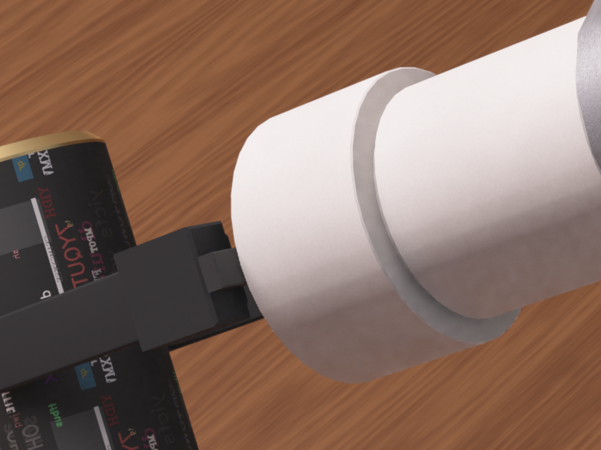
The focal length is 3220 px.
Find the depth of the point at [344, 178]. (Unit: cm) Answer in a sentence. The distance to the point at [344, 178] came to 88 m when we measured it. That 88 m doesn't fit this picture. I'd estimate 88 centimetres.
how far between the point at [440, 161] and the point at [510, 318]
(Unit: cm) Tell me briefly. Close to 7 centimetres.
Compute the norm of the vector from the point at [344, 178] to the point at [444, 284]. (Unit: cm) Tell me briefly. Roughly 4 centimetres.
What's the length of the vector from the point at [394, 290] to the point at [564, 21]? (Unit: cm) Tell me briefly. Around 85.1 centimetres.
